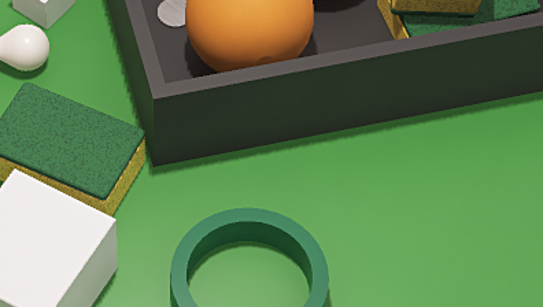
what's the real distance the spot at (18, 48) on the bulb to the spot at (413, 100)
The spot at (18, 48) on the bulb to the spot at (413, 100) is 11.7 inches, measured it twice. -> 11.7 inches
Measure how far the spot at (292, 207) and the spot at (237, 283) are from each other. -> It comes to 3 inches.
